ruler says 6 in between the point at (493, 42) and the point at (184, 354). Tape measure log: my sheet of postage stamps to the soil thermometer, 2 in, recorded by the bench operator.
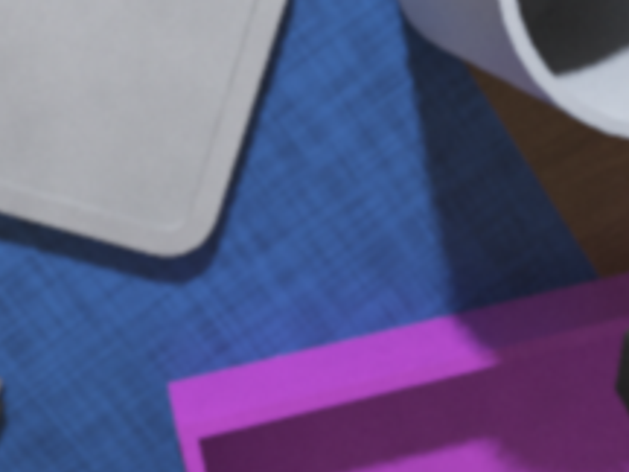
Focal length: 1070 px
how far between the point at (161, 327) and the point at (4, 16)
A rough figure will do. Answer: 4 in
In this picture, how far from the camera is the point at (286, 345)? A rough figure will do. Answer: 14 in
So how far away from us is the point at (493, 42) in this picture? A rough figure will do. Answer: 9 in
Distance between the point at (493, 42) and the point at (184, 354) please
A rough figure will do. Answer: 6 in
